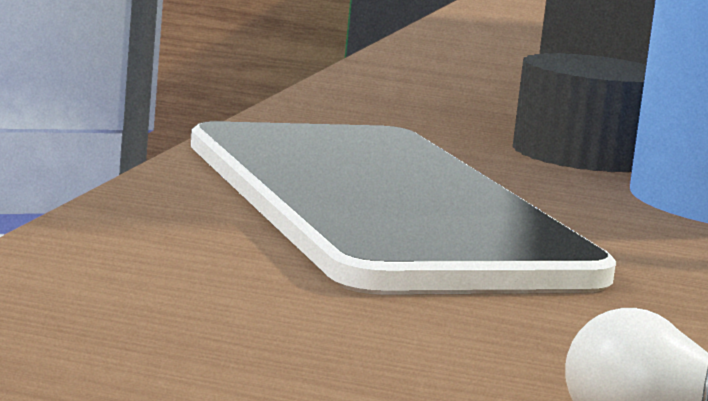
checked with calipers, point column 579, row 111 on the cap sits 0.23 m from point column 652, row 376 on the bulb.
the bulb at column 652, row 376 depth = 0.31 m
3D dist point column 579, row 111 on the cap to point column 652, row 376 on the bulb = 0.23 m
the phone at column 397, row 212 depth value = 0.43 m
